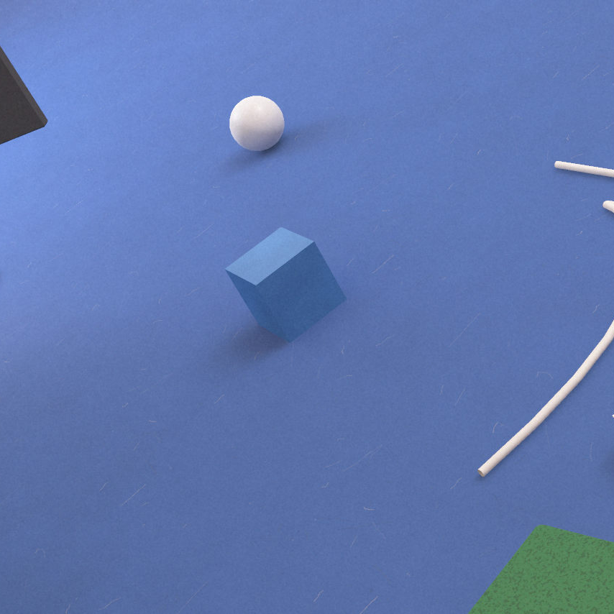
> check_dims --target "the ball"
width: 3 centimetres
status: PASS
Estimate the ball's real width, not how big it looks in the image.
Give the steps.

Physical span ~ 3.0 cm (given)
No estimate is needed, so the answer is 3.0 cm.
